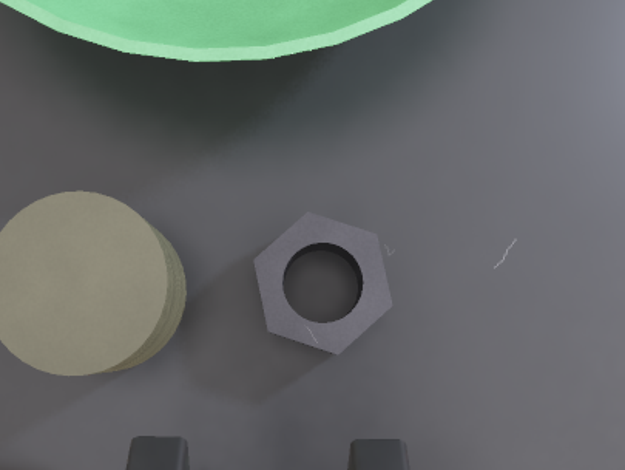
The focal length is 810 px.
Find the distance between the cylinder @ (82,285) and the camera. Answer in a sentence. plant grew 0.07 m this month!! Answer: I'd say 0.186 m.
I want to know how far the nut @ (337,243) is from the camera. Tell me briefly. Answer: Looks like 0.205 m.
